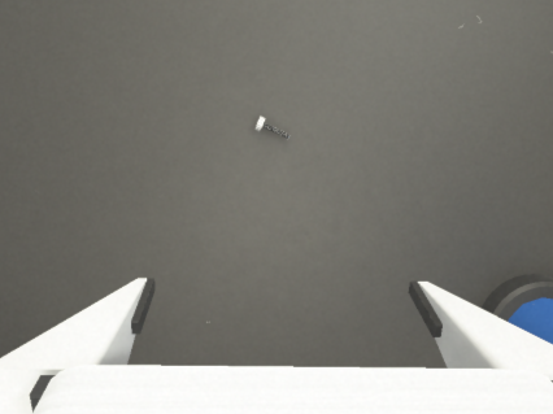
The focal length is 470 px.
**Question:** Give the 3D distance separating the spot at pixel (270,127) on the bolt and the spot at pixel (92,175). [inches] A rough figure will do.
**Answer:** Straight line: 6 in.

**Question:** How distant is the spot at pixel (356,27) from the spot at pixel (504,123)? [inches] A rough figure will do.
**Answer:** They're about 6 in apart.

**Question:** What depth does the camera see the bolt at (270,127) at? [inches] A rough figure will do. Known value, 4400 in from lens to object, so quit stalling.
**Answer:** 4400 in can't be right. It looks like about 15 in.

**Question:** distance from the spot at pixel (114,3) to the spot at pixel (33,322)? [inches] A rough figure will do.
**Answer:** Somewhere around 11 in.

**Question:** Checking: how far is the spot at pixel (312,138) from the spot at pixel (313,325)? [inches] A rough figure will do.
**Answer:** About 6 in apart.

